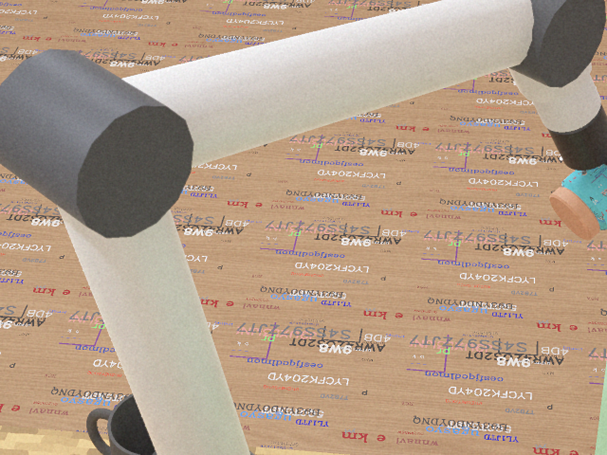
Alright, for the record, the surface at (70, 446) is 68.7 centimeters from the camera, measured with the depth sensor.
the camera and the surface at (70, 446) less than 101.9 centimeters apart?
yes
